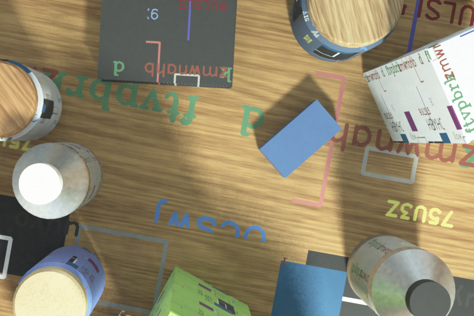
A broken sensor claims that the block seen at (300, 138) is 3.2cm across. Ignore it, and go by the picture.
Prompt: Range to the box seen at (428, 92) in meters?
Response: 0.587 m

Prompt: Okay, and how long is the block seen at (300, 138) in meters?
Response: 0.067 m

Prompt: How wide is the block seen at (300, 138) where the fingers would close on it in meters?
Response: 0.035 m

